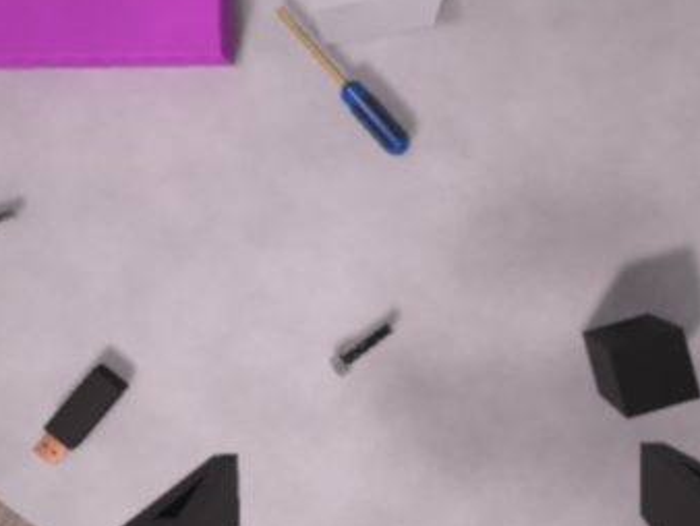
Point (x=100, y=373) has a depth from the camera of 28.8 cm.
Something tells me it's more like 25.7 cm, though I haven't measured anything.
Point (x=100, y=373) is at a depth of 28.8 cm.
